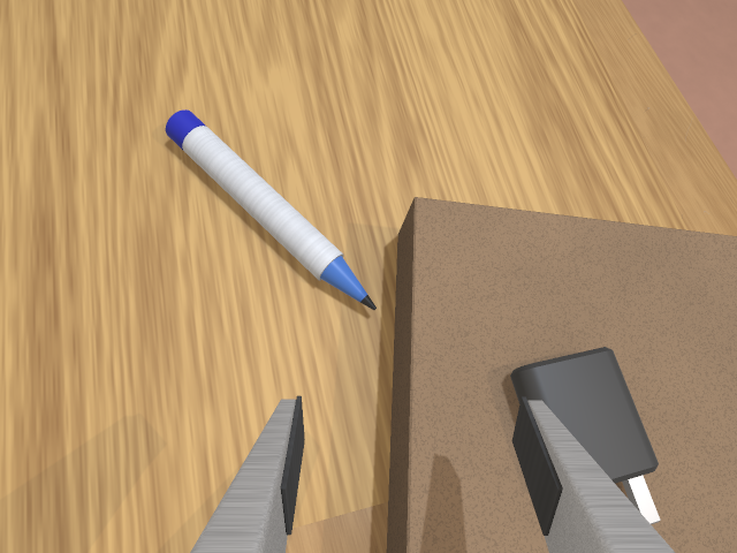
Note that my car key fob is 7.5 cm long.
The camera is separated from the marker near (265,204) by 23 cm.
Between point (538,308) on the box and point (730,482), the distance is 9.8 cm.
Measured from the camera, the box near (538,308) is 20.5 cm away.
